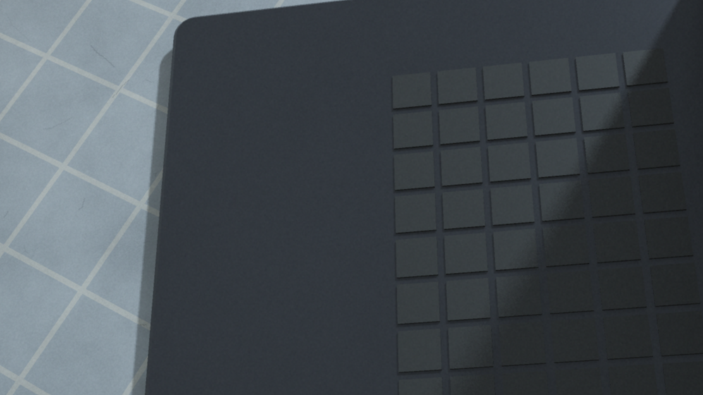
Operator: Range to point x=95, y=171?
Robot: 519 mm.
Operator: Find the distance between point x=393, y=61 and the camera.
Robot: 502 mm.
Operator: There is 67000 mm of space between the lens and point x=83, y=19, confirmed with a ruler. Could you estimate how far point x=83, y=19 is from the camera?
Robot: I think there's been a mix-up: it looks like 559 mm, not 67000 mm.
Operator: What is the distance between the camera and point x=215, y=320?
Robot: 462 mm.
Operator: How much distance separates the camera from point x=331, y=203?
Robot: 476 mm.
